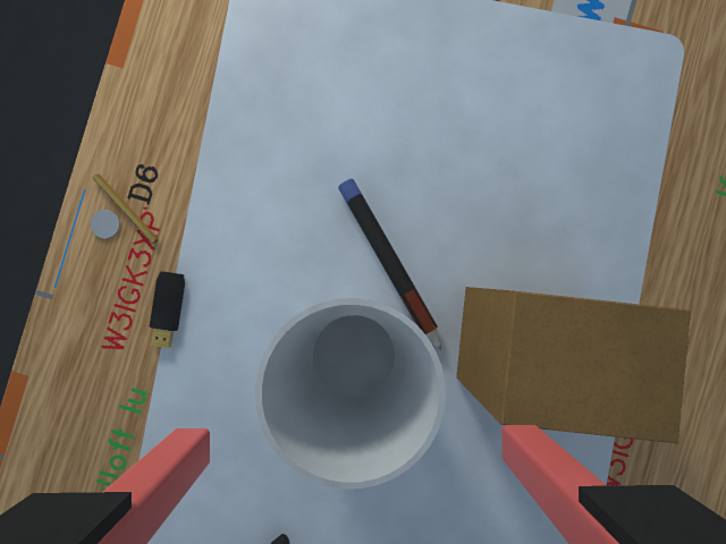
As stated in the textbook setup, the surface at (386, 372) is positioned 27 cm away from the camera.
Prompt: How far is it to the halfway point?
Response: 13.5 cm

